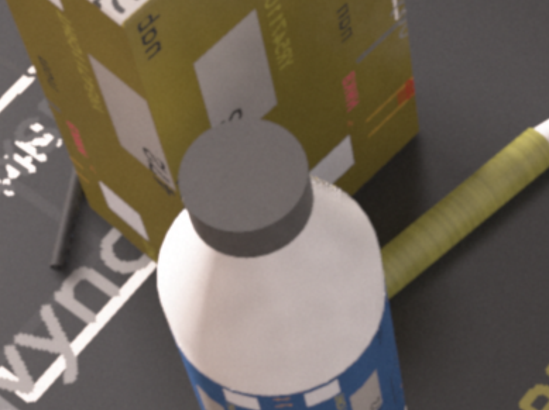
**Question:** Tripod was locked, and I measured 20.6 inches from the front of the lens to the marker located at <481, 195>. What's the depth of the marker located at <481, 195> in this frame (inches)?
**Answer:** 20.6

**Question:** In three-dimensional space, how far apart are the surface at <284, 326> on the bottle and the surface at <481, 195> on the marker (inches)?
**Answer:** 4.9

